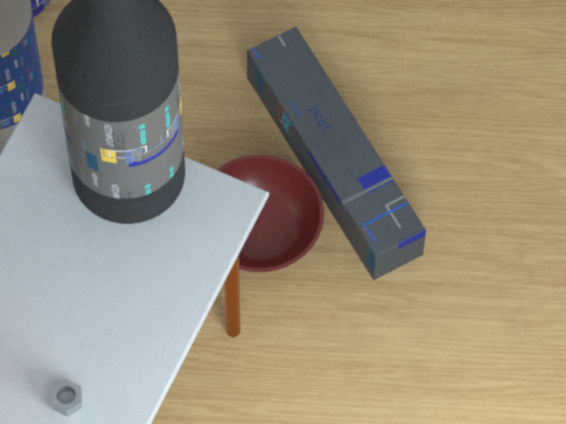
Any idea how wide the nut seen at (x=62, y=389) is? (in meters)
0.02 m.
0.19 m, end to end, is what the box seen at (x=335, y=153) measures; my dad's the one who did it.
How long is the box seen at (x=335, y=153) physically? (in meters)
0.19 m.
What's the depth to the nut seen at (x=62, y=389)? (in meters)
1.6 m.
